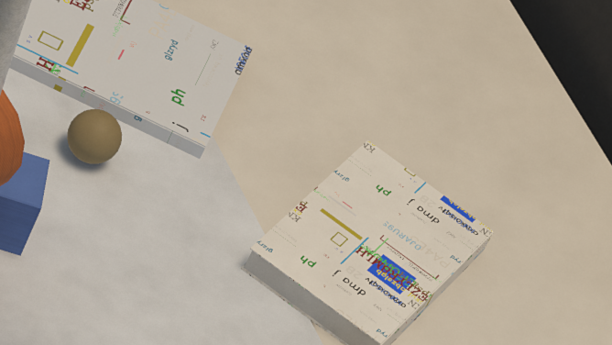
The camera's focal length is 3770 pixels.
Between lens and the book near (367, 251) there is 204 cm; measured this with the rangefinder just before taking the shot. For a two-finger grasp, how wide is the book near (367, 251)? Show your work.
Depth ≈ 204.0 cm (as stated)
Edge pixels: (301, 201), (434, 299)
Span in pixels = √((434 − 301)² + (299 − 201)²) = 165 px
Actual span = depth × span in pixels ÷ focal length = 204.0 × 165 ÷ 3770 = 8.9 cm
